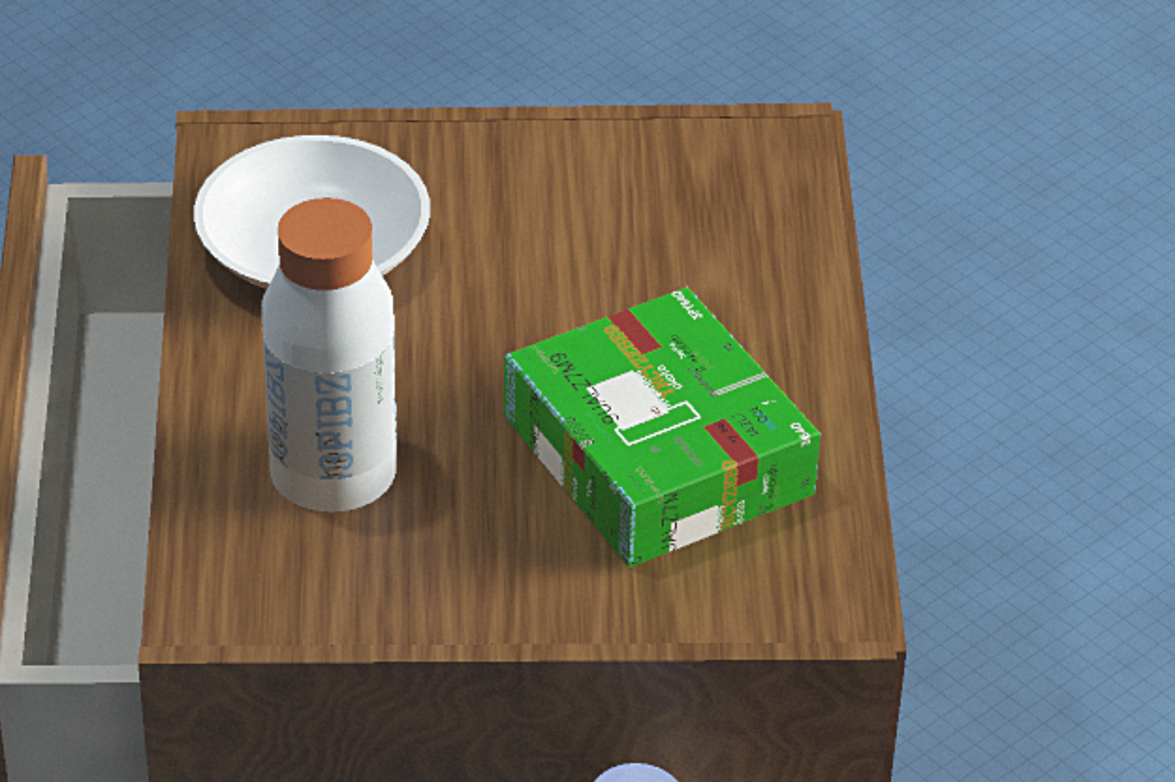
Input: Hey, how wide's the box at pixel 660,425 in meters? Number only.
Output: 0.08
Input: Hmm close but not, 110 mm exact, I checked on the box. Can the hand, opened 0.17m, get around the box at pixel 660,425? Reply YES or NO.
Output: YES.
